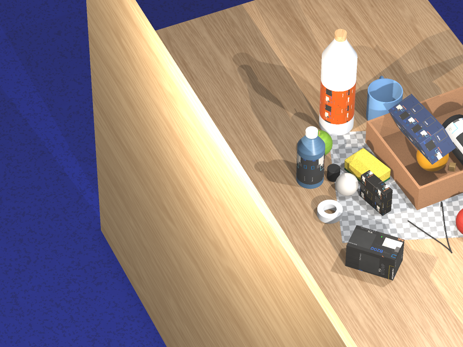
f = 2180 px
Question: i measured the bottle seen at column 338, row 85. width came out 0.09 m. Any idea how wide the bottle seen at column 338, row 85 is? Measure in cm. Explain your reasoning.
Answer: Actual size = 9.0 cm (given)
No estimate is needed, so the answer is 9.0 cm.
